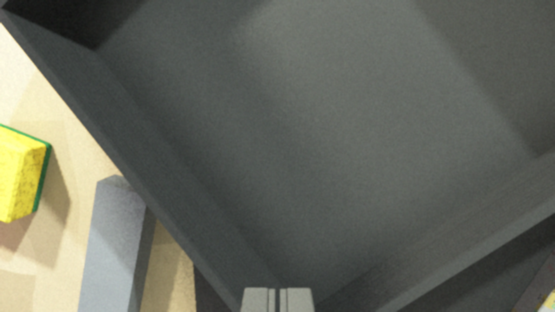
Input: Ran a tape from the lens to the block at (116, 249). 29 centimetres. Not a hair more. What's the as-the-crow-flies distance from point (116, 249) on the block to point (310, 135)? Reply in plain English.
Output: 13.5 centimetres
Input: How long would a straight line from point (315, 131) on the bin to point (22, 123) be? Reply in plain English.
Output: 19 centimetres
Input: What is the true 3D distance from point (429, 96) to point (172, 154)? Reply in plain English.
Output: Straight line: 14.9 centimetres.
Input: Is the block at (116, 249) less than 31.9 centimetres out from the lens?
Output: yes
